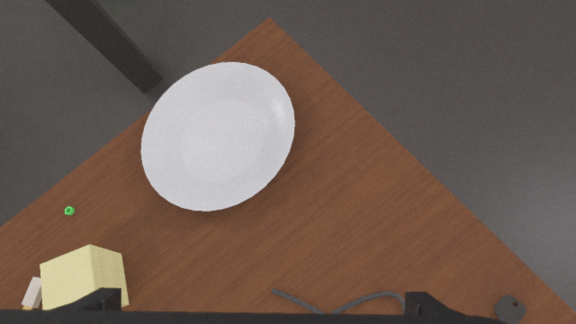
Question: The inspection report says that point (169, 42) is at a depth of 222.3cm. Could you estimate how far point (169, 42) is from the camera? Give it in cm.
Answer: According to the information above, 222.3cm.

